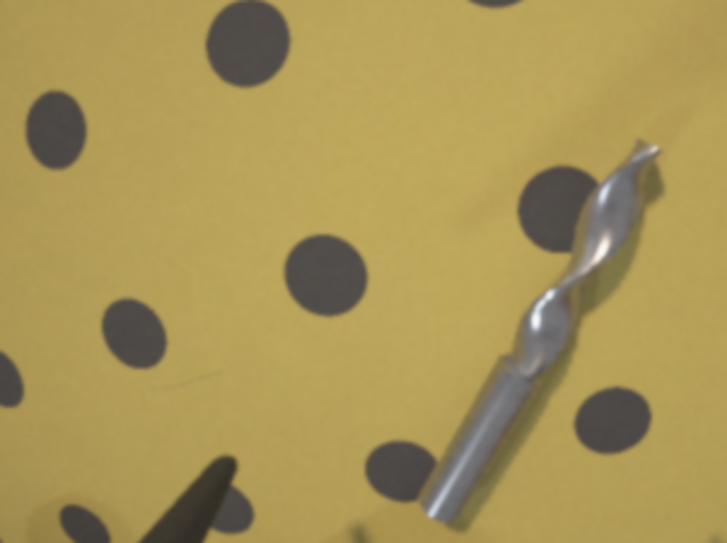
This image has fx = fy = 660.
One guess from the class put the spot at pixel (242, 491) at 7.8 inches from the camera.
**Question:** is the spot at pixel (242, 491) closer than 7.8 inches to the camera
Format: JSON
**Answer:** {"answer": true}

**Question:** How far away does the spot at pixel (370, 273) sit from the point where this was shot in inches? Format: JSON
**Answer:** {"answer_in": 5.7}

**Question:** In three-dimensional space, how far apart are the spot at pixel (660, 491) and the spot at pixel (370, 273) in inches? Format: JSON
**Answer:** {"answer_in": 3.6}

